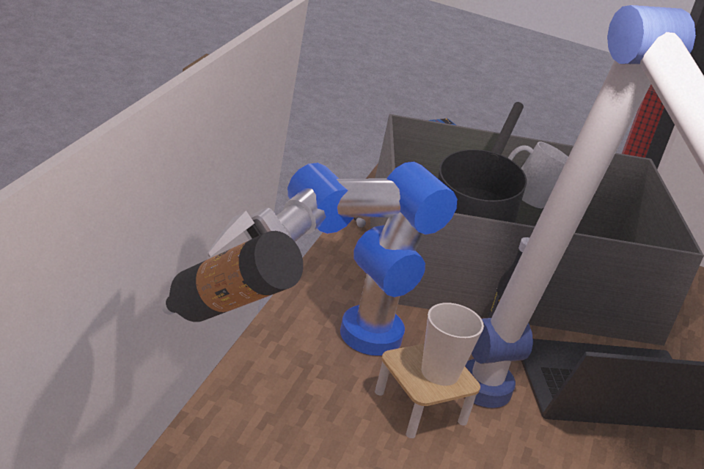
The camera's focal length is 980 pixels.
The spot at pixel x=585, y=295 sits 1.9 meters from the camera.
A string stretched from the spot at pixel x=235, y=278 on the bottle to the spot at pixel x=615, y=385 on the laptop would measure 0.7 meters.
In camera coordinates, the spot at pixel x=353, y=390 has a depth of 1.7 meters.
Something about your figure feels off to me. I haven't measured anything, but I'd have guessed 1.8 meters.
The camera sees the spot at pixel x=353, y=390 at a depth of 1.7 meters.
